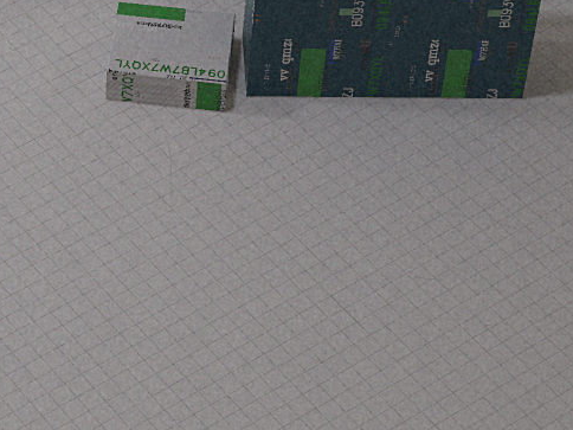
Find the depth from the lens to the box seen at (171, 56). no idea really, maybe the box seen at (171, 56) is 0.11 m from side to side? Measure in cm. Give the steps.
Actual size: about 8.5 cm
Edge pixels: (110, 50), (230, 62)
Size in the image = sqrt((230 - 110)^2 + (62 - 50)^2) = 121 px
Focal length: about 2820 px
Depth = focal length * actual size / size in the image = 2820 * 8.5 / 121 = 198.1 cm
